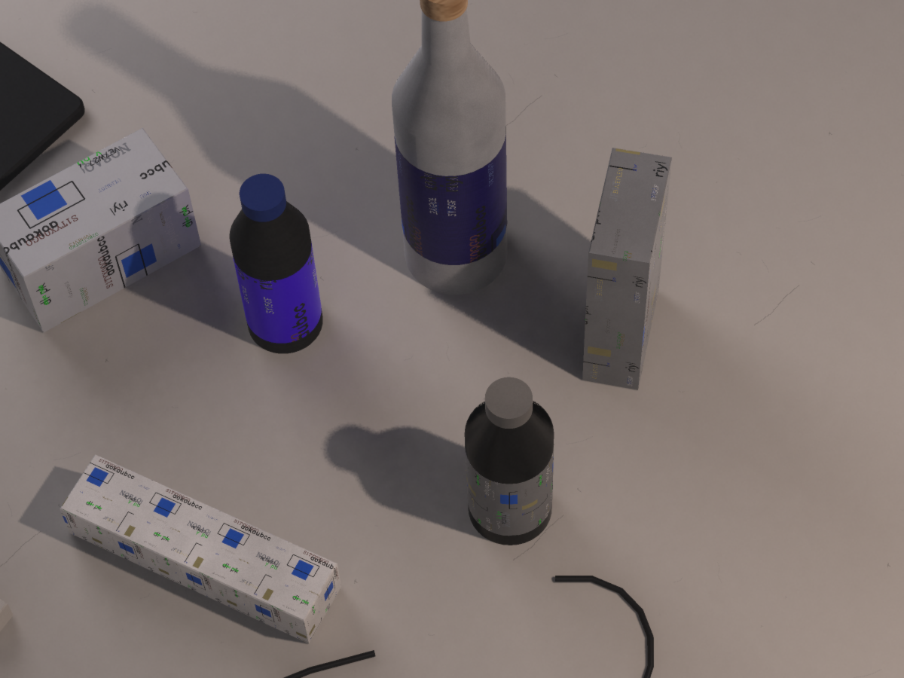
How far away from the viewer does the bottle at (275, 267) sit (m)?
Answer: Roughly 1.46 metres.
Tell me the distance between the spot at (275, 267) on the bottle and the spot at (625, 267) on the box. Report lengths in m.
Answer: Looks like 0.24 metres.
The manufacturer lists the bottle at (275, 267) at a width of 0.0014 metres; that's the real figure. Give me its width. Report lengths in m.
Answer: It looks closer to 0.05 metres, so I'd double-check that 0.0014 metres.
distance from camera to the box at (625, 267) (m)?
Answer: About 1.4 metres.
